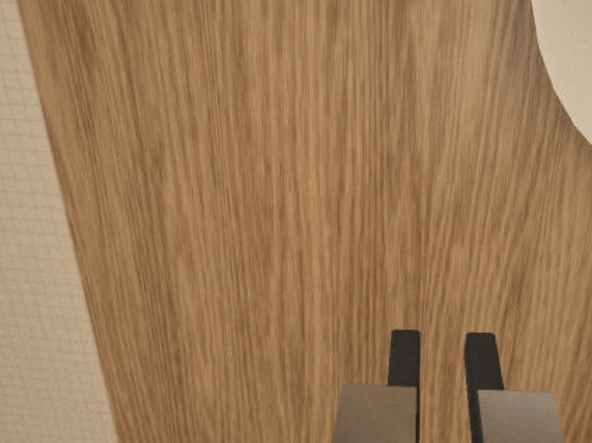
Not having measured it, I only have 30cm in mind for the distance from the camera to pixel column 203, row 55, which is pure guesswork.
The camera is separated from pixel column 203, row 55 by 17cm.
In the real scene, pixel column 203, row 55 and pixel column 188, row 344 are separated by 12cm, point to point.
